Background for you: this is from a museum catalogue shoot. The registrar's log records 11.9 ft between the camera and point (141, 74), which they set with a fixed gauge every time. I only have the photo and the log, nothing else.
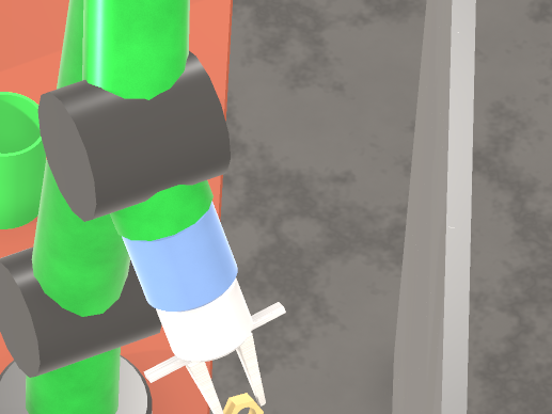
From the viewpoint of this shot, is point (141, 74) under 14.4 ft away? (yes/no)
Yes.
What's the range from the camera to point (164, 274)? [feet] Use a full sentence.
The distance between the lens and point (164, 274) is 12.1 ft.
